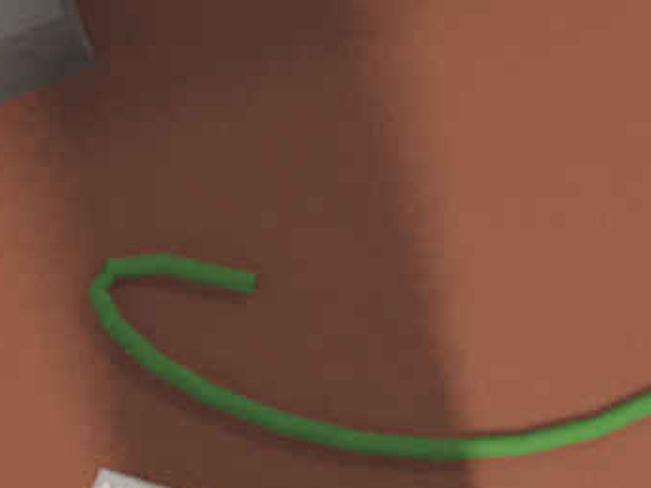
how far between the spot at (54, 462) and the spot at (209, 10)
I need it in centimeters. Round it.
9 centimetres
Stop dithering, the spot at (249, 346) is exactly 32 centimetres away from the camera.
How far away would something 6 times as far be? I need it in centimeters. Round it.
192 centimetres
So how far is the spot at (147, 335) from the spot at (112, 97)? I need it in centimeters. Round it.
4 centimetres
